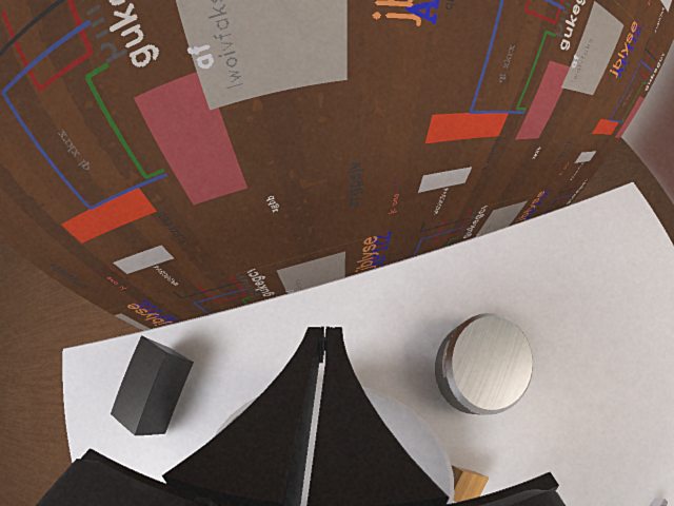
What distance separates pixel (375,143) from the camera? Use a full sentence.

The depth of pixel (375,143) is 0.25m.

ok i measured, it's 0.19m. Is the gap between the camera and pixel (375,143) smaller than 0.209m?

yes

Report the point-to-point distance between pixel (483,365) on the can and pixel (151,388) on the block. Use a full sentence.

The vector from pixel (483,365) on the can to pixel (151,388) on the block has a length of 0.196m.

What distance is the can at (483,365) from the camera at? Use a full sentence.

Along the camera's viewing axis, the can at (483,365) is 0.136m out.

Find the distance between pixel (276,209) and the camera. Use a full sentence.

Along the camera's viewing axis, pixel (276,209) is 0.219m out.

